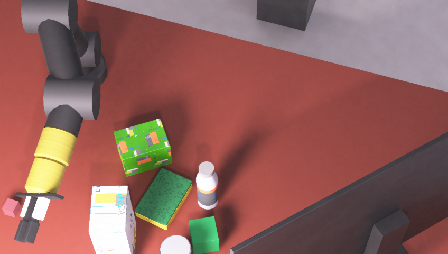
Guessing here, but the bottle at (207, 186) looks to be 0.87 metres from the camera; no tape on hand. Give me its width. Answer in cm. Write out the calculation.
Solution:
Distance from the camera ≈ 151.5 cm
Opposite edges: (196, 186), (217, 184)
Size in the image = √((217 - 196)² + (186 - 184)²) = 21 px
Focal length ≈ 770 px
Real size = distance from the camera · size in the image / focal length = 151.5 · 21 / 770 = 4.1 cm
